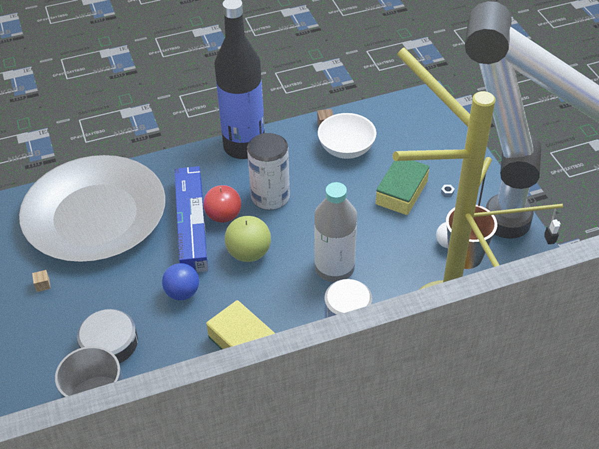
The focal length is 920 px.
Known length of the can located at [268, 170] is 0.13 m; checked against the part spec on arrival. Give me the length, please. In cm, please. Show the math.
True span: about 13.0 cm, as given
No estimate is needed, so the answer is 13.0 cm.
